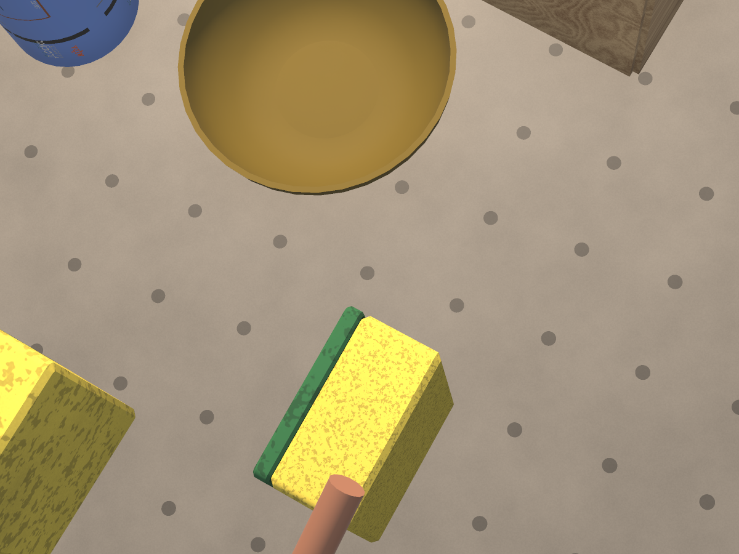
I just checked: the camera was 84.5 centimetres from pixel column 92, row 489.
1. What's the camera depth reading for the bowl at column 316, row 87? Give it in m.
The depth is 0.888 m.
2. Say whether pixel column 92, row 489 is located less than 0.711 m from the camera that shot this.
No.
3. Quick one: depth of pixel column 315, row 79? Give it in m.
That's 0.889 m.
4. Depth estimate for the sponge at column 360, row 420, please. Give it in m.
0.519 m from the camera.
